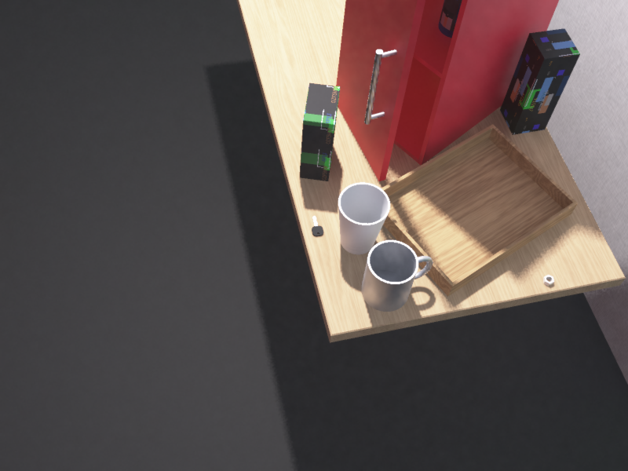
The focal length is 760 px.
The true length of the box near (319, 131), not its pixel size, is 0.18m.
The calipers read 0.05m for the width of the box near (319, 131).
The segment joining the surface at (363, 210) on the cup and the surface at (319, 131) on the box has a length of 0.15m.
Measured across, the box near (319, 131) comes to 0.05m.
